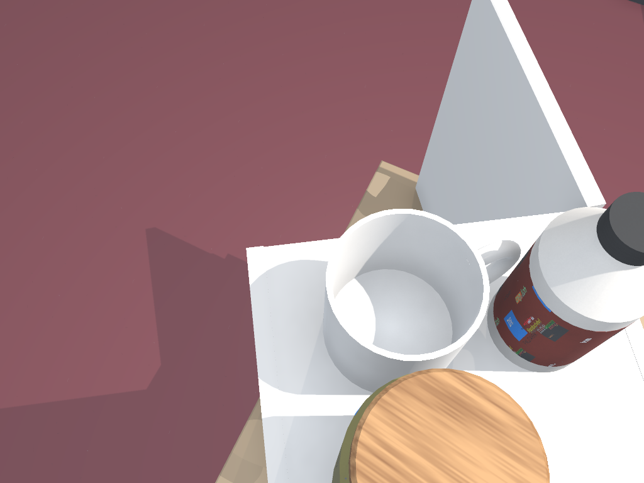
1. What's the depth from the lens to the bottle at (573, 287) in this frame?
Its depth is about 28.8 cm.
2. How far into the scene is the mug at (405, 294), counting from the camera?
39.3 cm.
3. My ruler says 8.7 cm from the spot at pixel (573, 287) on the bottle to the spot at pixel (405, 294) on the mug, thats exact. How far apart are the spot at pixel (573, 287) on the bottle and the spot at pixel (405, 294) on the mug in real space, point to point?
It comes to 8.7 cm.
